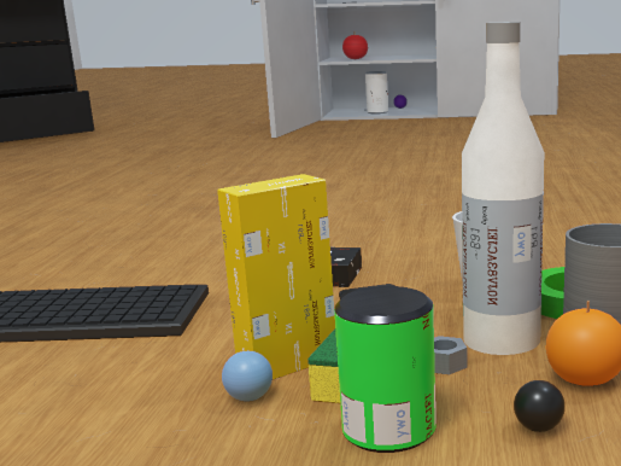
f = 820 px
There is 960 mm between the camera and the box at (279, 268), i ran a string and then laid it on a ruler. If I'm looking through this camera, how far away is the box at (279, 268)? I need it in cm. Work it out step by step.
Depth = 96.0 cm, as given
There's nothing to calculate: the depth is 96.0 cm.
